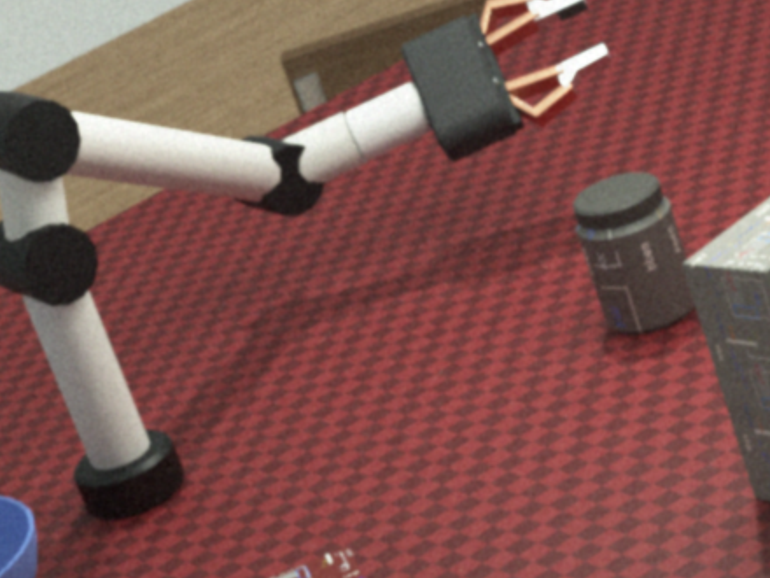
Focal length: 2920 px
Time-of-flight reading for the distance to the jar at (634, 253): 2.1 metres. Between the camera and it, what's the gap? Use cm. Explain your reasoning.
Depth = 210.0 cm (as stated)
No estimate is needed, so the answer is 210.0 cm.
